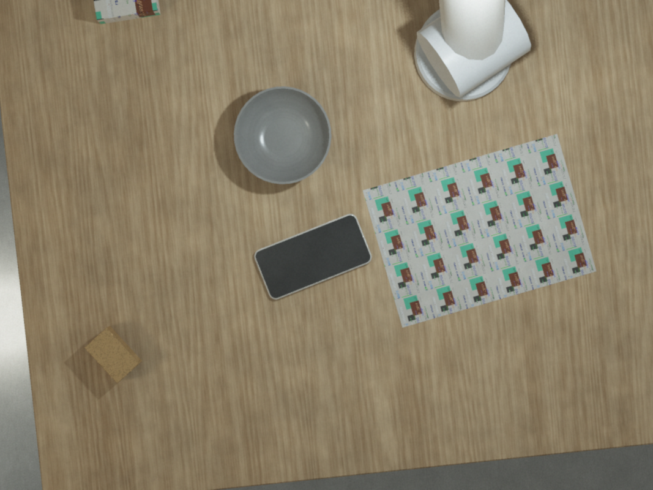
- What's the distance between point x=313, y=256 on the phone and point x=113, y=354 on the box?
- 0.32 m.
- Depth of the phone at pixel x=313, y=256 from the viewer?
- 1.85 m.
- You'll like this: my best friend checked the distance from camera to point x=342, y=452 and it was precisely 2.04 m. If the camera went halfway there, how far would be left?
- 1.02 m.
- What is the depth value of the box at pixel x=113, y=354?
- 1.99 m.
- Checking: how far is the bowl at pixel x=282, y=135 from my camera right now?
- 2.02 m.
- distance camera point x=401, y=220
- 2.03 m.
